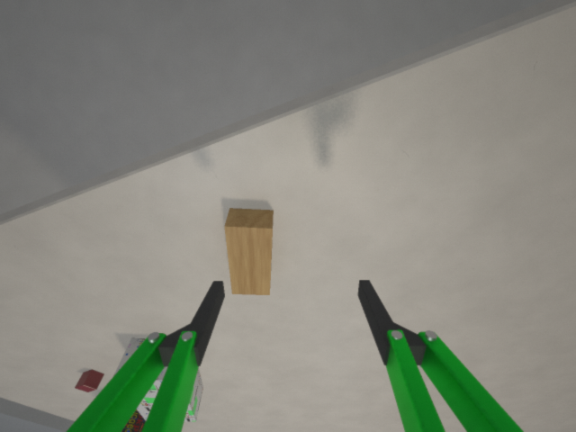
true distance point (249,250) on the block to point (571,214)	302 millimetres.
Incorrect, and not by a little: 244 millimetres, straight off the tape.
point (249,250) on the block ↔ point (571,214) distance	244 millimetres.
